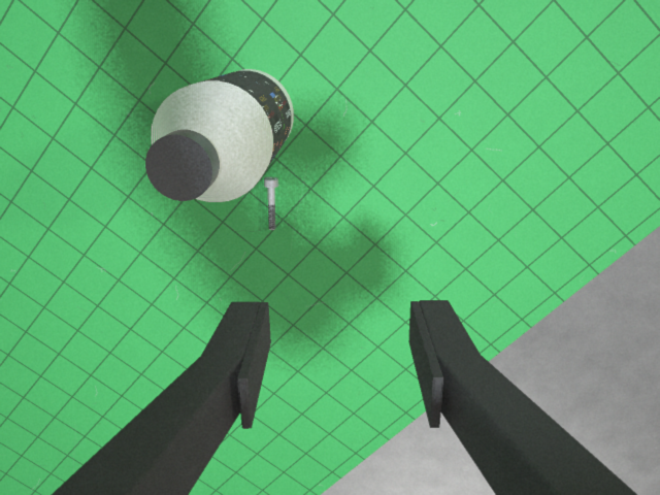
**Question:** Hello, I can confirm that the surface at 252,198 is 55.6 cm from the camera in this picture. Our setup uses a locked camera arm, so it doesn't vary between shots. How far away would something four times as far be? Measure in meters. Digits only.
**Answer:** 2.224

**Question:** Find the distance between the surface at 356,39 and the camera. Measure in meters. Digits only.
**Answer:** 0.489

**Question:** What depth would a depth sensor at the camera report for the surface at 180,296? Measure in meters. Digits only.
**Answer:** 0.608

